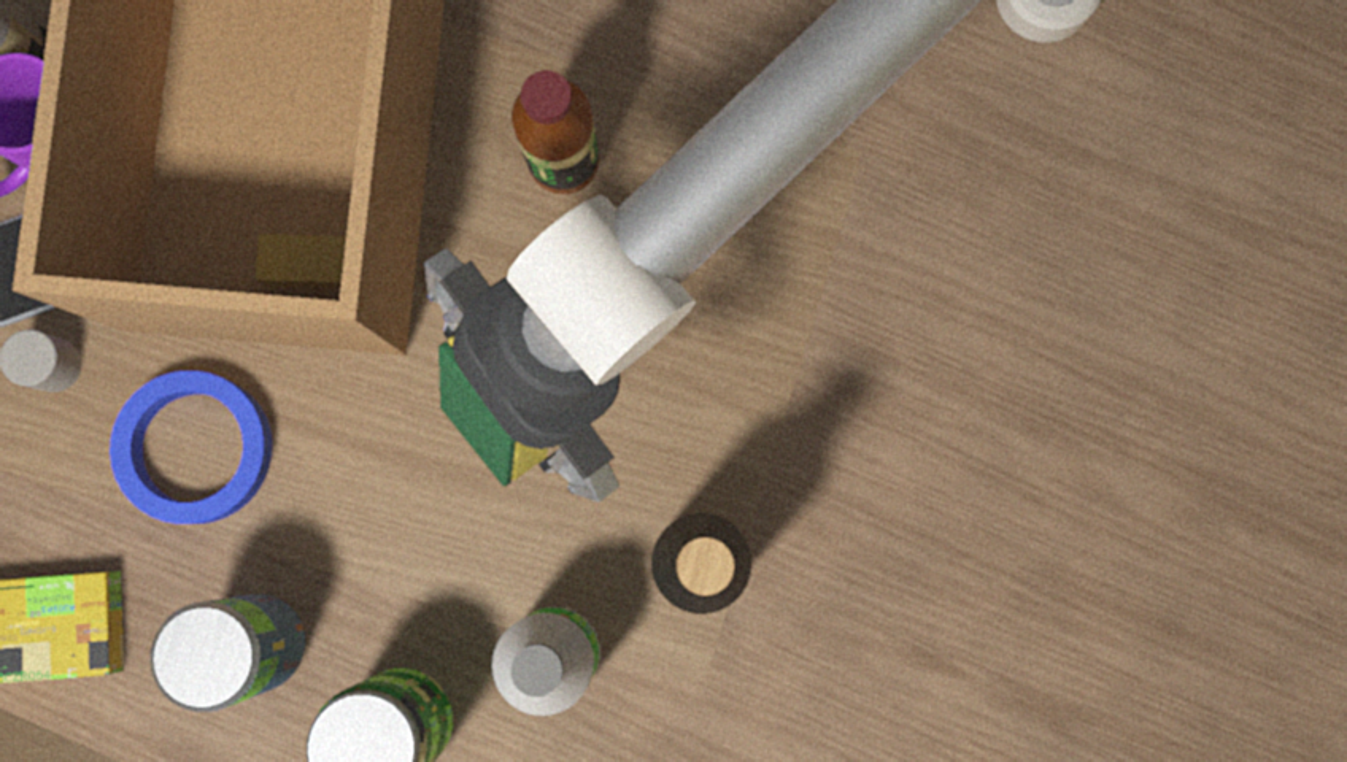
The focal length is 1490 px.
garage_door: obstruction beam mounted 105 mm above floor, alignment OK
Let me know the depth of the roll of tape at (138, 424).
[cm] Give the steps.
Real span ~ 10.8 cm
Edge pixels: (110, 447), (272, 447)
Apparent span = 272 - 110 = 162 px
Depth = focal length * real span / apparent span = 1490 * 10.8 / 162 = 99.3 cm
